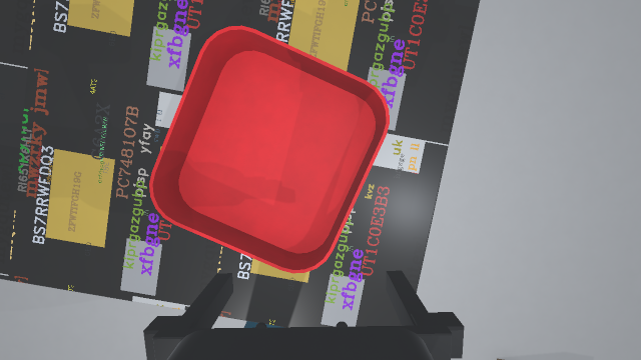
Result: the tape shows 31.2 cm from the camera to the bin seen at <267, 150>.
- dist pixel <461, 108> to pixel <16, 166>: 127.3 cm
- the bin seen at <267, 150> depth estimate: 31.2 cm
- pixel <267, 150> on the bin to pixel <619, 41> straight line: 160.7 cm
